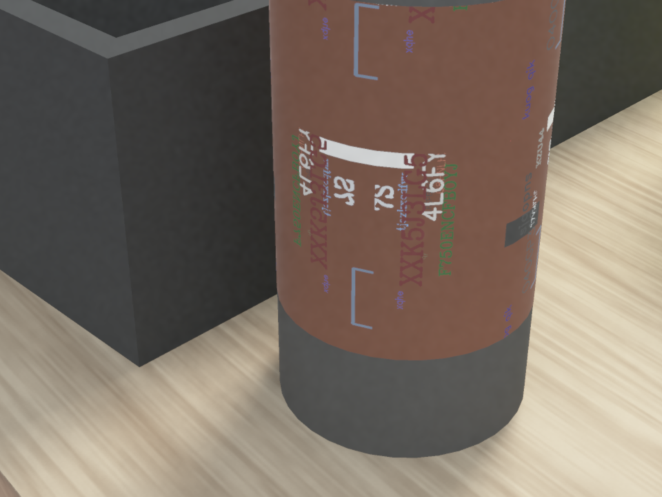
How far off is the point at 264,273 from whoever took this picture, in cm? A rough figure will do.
~47cm

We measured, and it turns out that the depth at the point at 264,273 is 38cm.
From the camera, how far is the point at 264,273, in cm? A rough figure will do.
38cm

